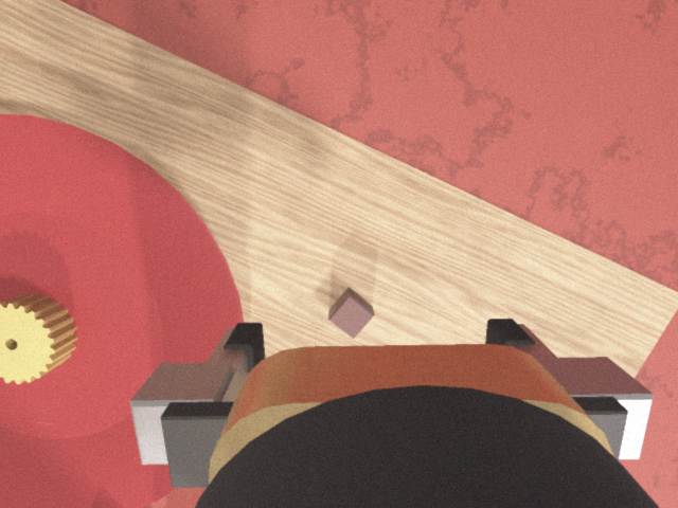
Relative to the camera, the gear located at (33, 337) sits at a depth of 23.1 cm.
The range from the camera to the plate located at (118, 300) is 24.9 cm.
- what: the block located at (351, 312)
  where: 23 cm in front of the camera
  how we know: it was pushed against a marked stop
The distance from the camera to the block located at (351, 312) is 23 cm.
